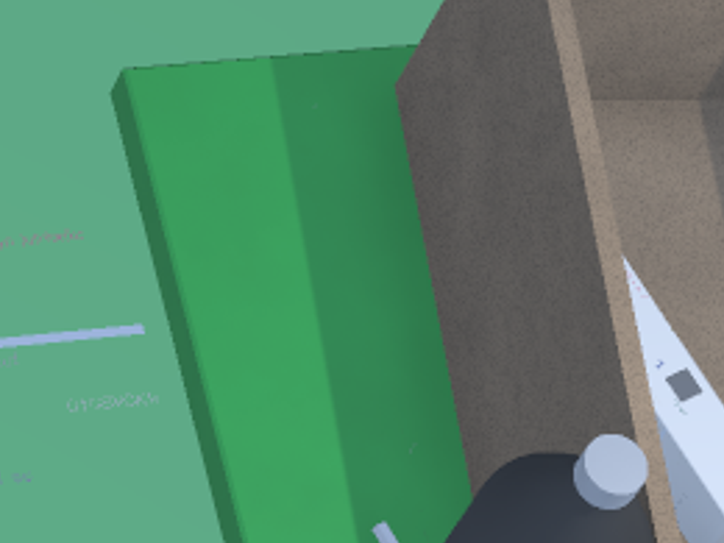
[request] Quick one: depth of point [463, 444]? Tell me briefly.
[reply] 3.09 metres from the camera.
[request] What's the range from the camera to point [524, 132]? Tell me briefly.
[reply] 3 metres from the camera.
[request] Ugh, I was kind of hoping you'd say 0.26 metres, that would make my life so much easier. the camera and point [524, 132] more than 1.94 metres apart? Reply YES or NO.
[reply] YES
